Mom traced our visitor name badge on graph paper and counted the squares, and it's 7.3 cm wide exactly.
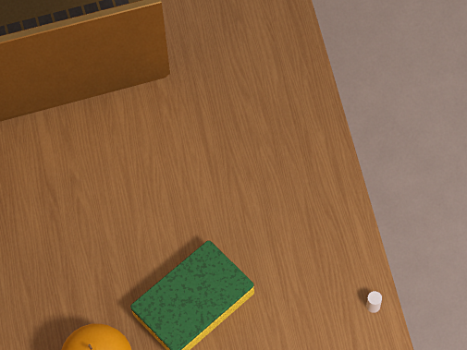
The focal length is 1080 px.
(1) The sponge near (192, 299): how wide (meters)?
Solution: Approx. 0.078 m.
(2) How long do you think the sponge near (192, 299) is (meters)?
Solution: Approx. 0.117 m.
